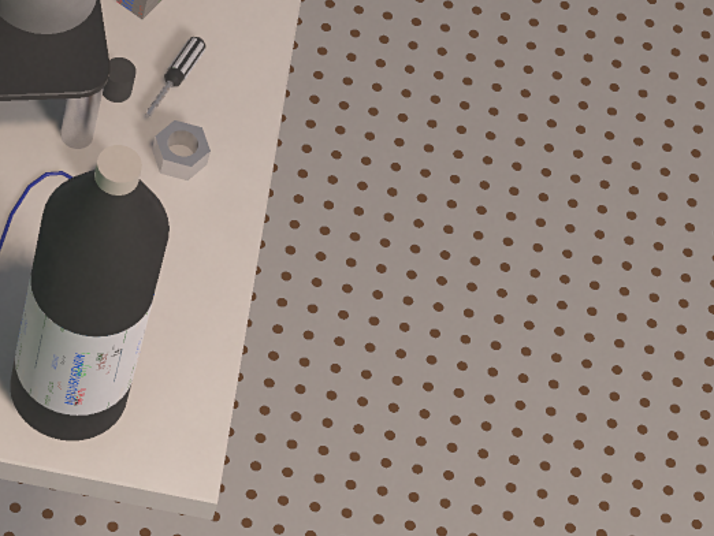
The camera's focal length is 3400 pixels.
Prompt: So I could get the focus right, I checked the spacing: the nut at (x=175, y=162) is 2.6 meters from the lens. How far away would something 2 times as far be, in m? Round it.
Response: That would be 5.2 meters.

